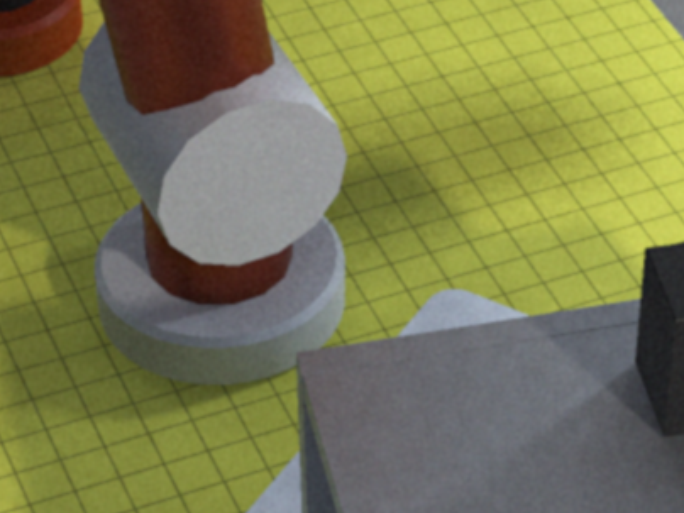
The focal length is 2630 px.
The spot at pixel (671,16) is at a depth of 315 cm.
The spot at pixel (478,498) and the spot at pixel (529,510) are 2 cm apart.
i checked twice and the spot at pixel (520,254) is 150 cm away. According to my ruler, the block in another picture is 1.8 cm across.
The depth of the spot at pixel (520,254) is 150 cm.
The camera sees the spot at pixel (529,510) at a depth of 113 cm.
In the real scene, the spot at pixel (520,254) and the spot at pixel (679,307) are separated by 38 cm, point to point.
